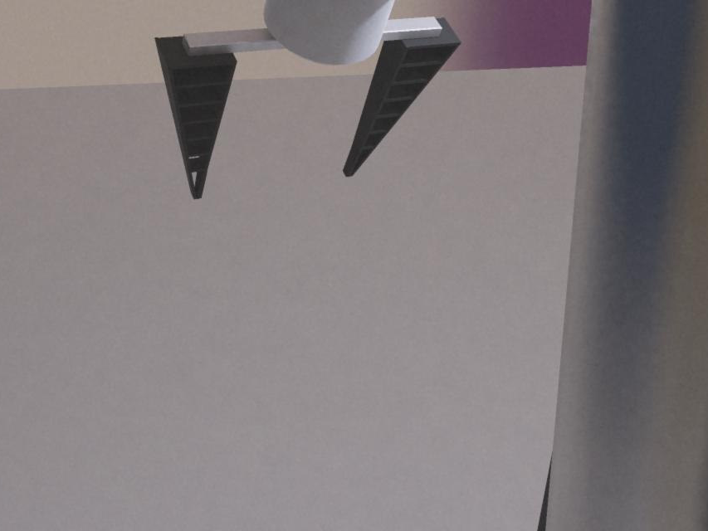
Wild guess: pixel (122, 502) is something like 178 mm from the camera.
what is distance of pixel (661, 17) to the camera 202 mm.
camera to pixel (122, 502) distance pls 2131 mm.
